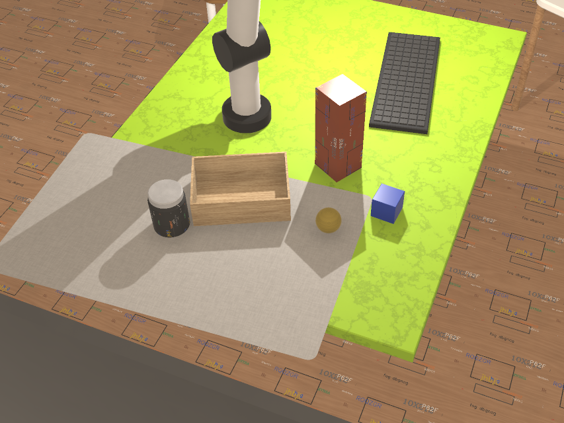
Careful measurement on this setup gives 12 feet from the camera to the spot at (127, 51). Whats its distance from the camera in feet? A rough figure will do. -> 12 feet
